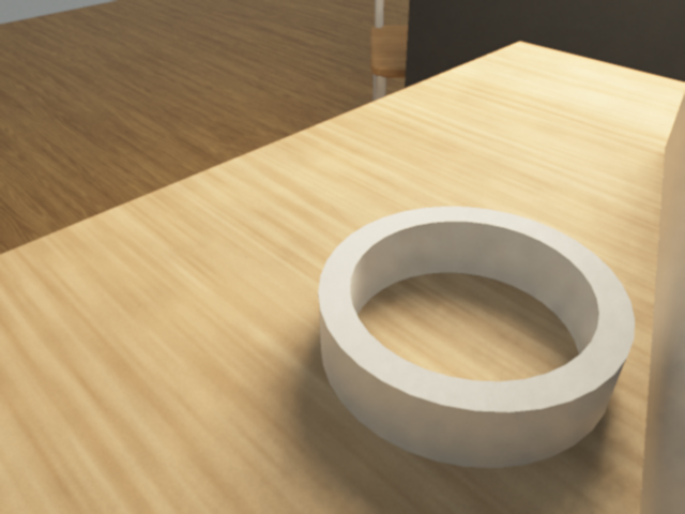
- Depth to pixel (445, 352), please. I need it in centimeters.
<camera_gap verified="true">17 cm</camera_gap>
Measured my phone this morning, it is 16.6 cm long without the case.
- 17 cm
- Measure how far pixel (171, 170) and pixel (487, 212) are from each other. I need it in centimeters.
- Roughly 180.4 cm
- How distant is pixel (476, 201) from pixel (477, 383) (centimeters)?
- Roughly 11.5 cm
